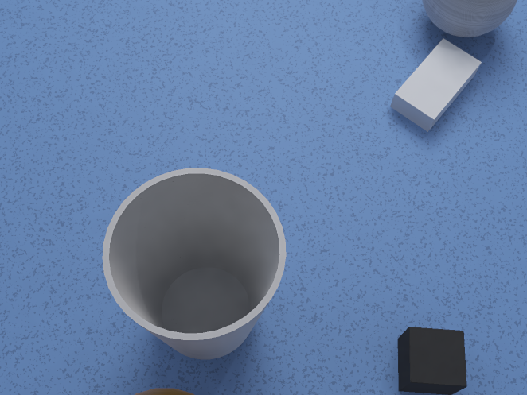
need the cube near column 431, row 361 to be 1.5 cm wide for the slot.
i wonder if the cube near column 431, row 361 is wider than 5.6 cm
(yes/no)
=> no
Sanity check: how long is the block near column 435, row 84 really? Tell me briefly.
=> Estimated 6.4 cm.
